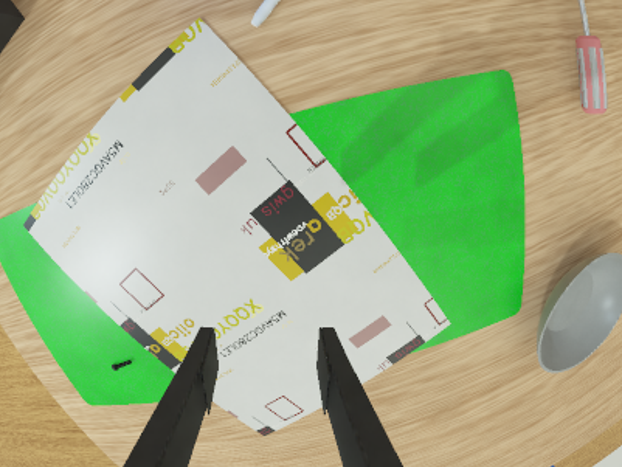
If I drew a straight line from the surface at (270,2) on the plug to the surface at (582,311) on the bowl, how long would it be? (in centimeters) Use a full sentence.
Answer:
The Euclidean distance from the surface at (270,2) on the plug to the surface at (582,311) on the bowl measures 40.5 centimetres.
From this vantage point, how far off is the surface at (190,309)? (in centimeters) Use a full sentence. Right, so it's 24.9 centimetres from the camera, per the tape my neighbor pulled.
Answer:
The z-distance from the camera to the surface at (190,309) is 24.9 centimetres.
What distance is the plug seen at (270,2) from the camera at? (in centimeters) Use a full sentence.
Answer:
Measured from the camera, the plug seen at (270,2) is 17.5 centimetres away.
